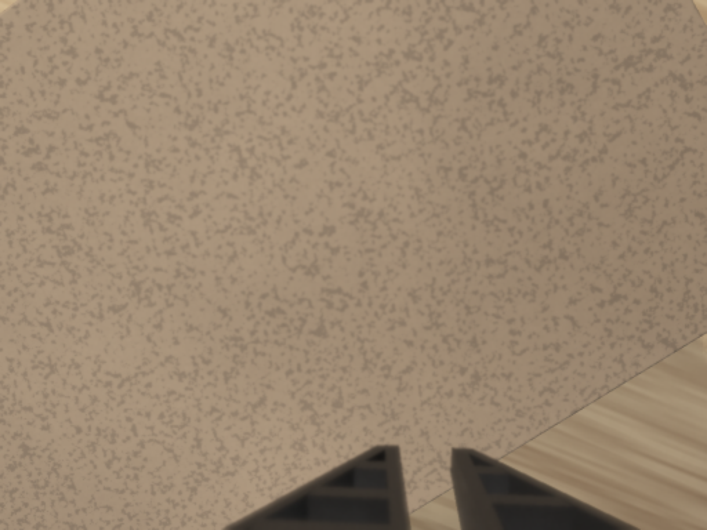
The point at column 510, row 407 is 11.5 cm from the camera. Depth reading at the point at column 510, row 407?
11.5 cm

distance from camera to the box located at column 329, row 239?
11 cm

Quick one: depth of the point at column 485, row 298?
11.2 cm

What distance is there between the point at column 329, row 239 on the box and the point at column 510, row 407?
4.4 cm

